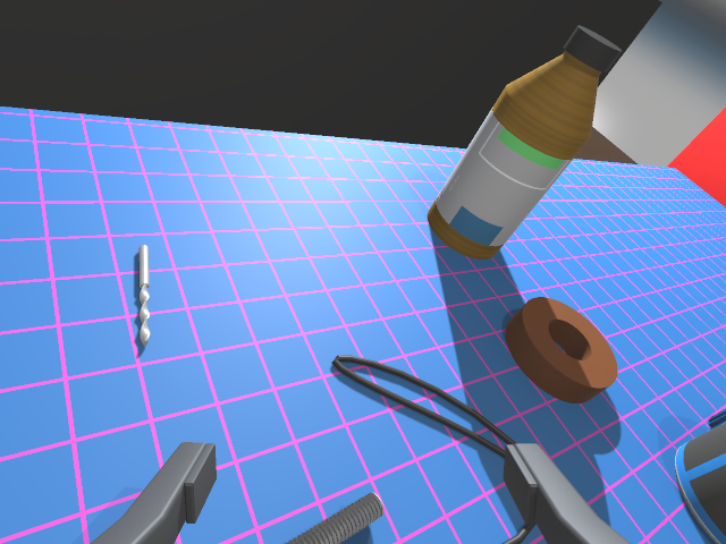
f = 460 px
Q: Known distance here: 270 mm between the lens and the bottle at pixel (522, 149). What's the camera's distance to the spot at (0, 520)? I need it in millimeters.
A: The camera is 133 mm from the spot at (0, 520).
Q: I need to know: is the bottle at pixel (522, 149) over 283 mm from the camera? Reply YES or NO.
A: NO.
